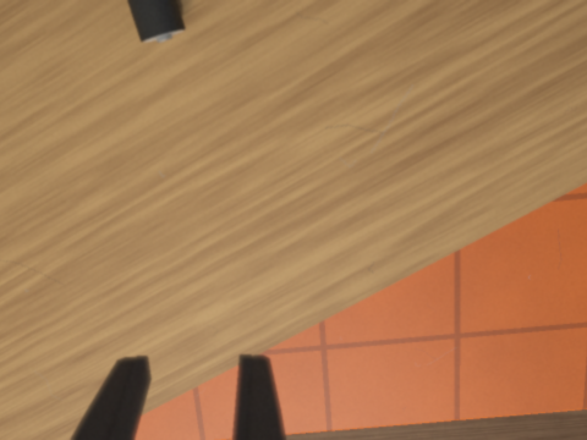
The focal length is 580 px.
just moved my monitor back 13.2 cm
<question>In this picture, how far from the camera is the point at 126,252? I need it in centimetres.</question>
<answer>approximately 20 centimeters</answer>
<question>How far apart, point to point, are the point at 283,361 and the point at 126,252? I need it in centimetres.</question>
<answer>approximately 7.1 centimeters</answer>
